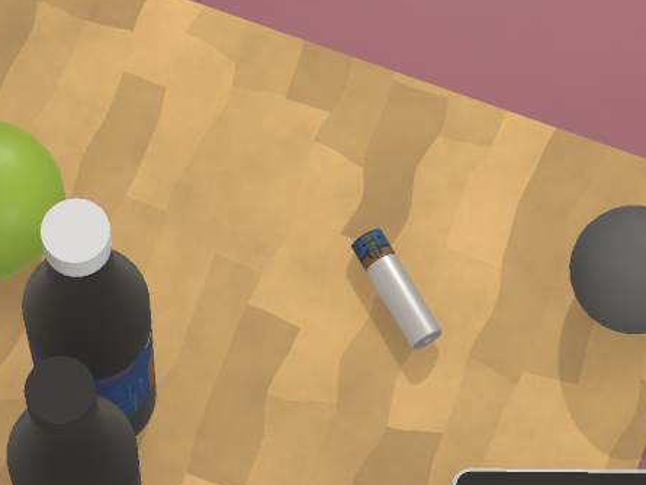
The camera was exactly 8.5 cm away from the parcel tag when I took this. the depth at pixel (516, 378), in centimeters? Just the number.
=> 125.1
